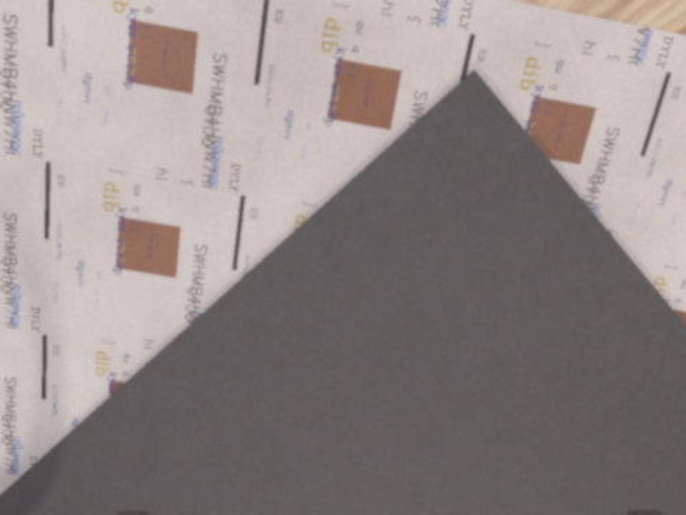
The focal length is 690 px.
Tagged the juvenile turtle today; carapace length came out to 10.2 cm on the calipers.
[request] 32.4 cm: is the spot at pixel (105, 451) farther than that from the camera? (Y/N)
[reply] N
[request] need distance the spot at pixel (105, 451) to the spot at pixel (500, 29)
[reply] about 20 cm
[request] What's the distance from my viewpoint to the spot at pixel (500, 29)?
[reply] about 20.2 cm
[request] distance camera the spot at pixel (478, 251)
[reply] about 22.6 cm
